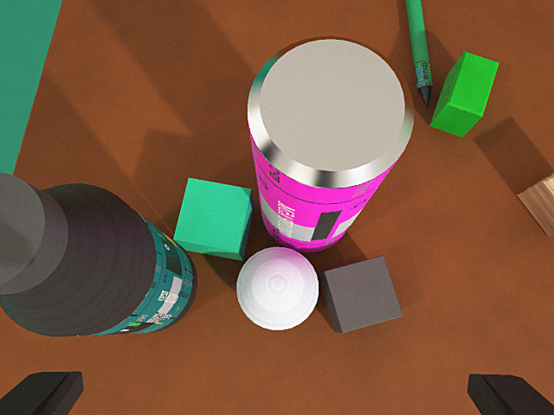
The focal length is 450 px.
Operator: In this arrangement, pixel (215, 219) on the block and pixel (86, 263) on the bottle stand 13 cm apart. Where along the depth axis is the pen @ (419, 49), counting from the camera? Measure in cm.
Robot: 36 cm.
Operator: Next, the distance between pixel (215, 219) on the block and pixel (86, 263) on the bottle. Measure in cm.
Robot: 13 cm.
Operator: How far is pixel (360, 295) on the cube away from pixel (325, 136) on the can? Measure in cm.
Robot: 14 cm.
